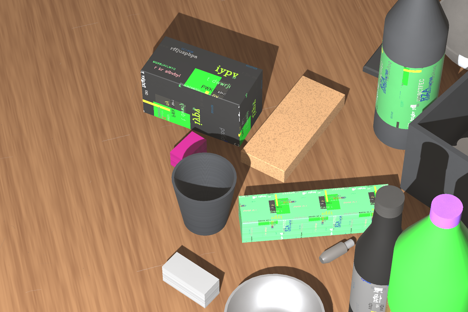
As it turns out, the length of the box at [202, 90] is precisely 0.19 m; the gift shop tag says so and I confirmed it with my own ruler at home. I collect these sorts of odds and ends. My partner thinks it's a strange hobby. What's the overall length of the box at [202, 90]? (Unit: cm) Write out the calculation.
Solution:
Physical span = 19.0 cm (as stated)
There's nothing to calculate: the length is 19.0 cm.
